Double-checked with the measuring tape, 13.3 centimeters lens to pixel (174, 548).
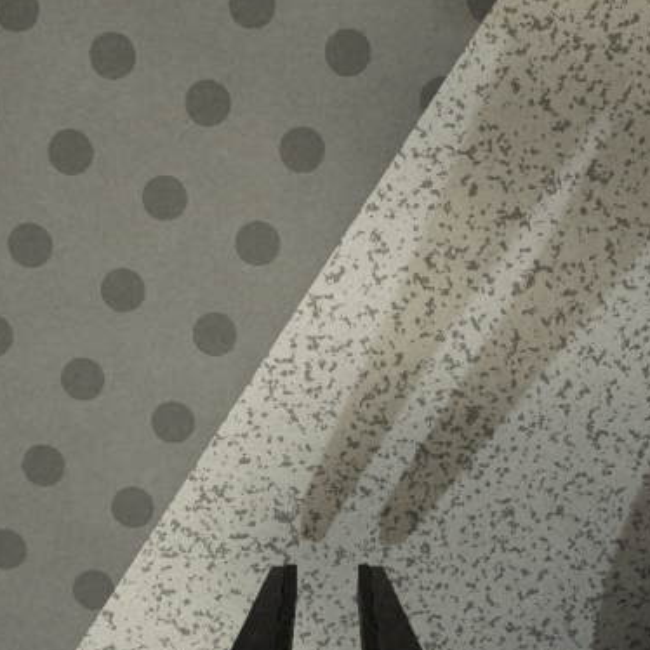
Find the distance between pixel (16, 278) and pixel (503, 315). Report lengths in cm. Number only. 9.1
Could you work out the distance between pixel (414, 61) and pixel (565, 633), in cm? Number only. 11.2
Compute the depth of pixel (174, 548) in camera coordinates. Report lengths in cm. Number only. 13.3
